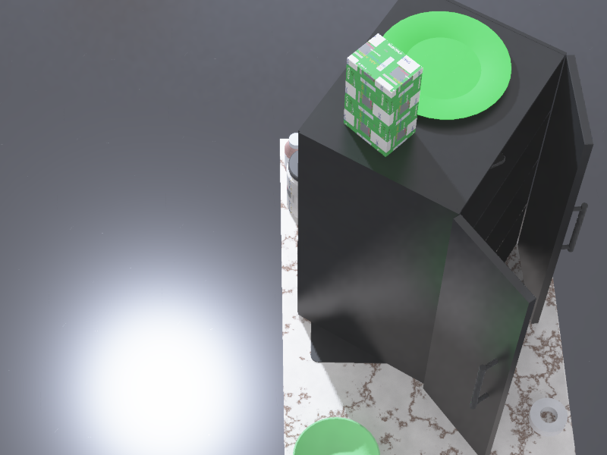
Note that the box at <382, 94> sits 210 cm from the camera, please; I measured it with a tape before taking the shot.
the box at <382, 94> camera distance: 210 cm
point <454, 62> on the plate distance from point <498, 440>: 73 cm
